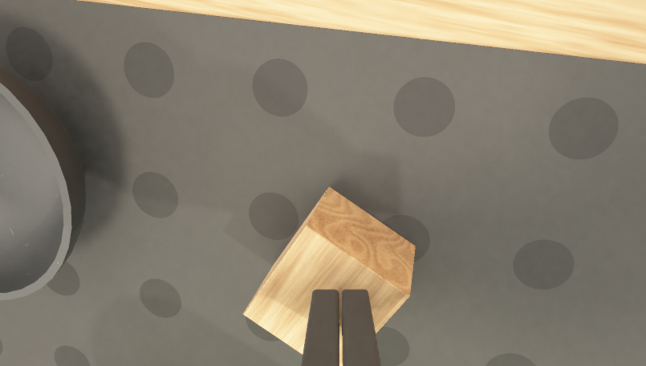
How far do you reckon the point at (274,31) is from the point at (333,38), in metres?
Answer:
roughly 0.019 metres
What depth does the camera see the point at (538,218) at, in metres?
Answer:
roughly 0.161 metres
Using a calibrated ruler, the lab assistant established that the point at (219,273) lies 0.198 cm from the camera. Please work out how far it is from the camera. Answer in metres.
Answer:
Roughly 0.198 metres. The 0.198 cm figure must have the wrong number or unit.
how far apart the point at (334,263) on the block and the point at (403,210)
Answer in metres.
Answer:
roughly 0.037 metres
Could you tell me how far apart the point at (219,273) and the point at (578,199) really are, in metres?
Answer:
roughly 0.133 metres
